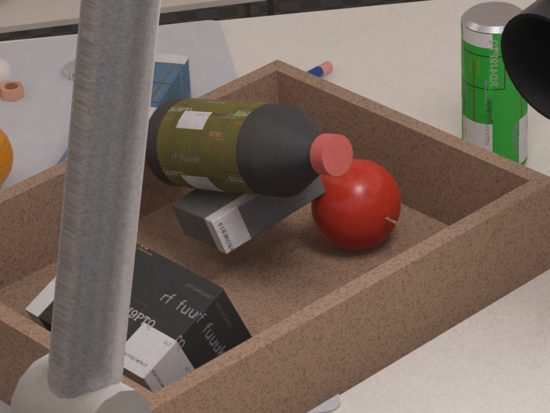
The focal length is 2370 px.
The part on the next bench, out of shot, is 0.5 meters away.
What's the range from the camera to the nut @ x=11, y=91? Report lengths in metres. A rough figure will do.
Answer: About 2.1 meters.
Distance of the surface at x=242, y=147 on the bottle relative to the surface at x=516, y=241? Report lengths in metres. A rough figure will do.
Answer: Close to 0.2 meters.
